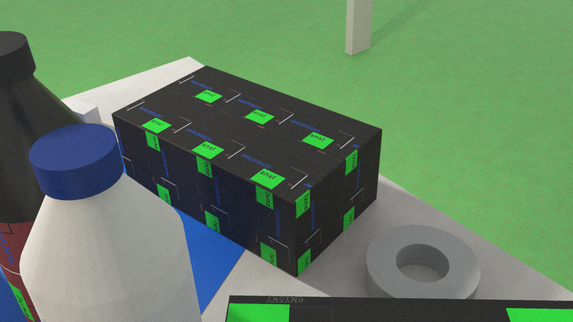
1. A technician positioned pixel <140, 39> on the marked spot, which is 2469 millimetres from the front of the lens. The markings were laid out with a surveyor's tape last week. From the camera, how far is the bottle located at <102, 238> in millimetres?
Approx. 165 millimetres.
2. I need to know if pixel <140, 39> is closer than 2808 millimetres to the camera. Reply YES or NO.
YES.
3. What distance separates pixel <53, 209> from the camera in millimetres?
Approx. 165 millimetres.
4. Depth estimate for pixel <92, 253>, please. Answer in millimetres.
Approx. 165 millimetres.
